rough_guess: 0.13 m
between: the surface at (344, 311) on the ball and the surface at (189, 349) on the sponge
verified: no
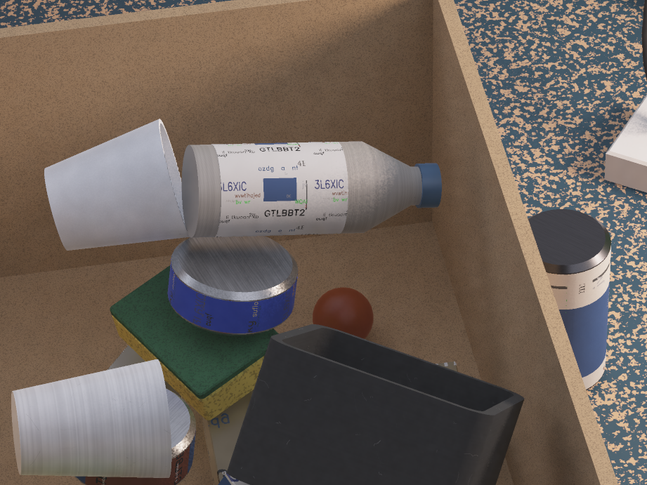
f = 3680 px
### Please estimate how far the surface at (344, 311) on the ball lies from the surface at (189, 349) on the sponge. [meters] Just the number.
0.15

